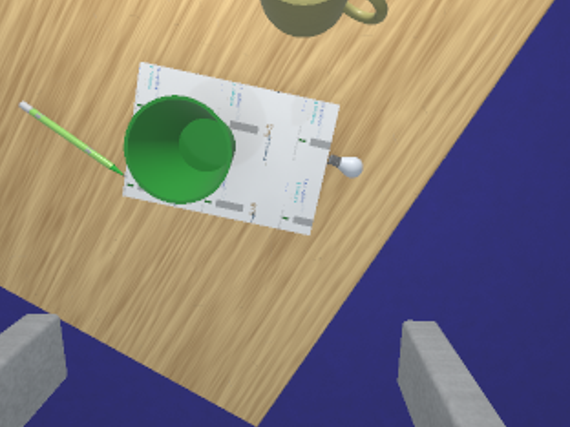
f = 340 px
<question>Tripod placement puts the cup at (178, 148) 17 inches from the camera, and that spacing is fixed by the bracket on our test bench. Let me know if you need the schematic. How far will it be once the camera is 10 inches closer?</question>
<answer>That comes to 7 inches.</answer>
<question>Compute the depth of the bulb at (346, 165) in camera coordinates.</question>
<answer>The camera is 17.5 inches from the bulb at (346, 165).</answer>
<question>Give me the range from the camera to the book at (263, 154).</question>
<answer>Depth: 17.2 inches.</answer>
